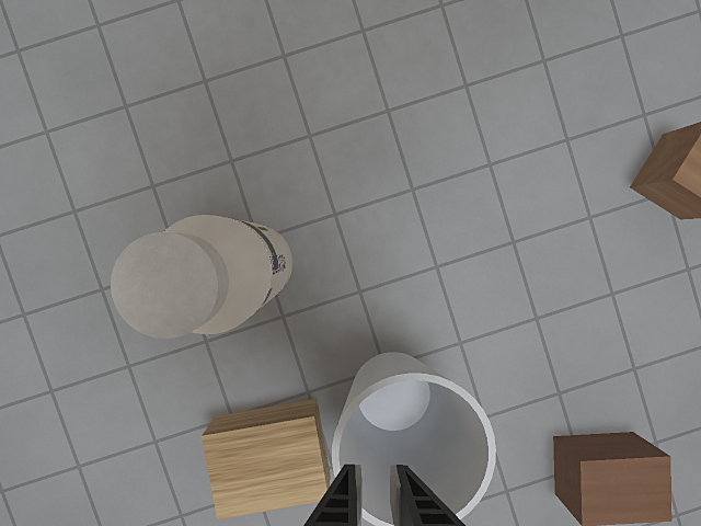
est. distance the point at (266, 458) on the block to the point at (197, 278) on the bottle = 148 mm
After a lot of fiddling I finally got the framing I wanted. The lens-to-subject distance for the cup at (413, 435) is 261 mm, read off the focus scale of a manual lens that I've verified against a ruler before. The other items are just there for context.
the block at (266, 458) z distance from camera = 246 mm
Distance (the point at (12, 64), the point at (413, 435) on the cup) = 300 mm
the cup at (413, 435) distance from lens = 261 mm
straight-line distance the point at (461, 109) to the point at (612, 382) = 181 mm
